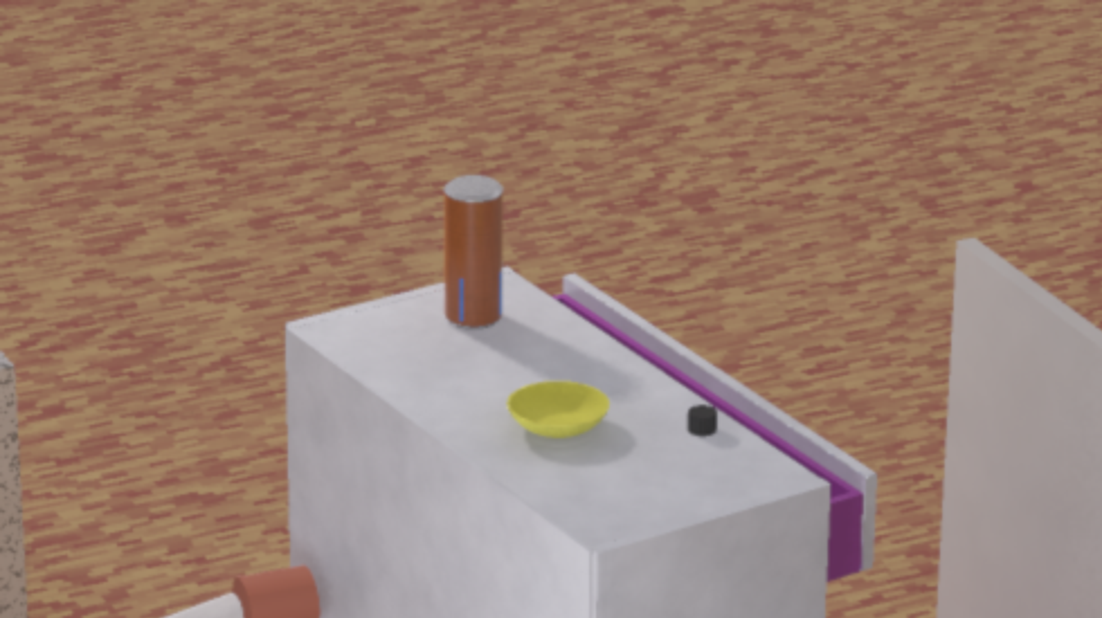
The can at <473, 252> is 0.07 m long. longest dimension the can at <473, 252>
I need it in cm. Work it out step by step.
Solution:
Actual size ~ 7.0 cm (your figure)
So the length is 7.0 cm.
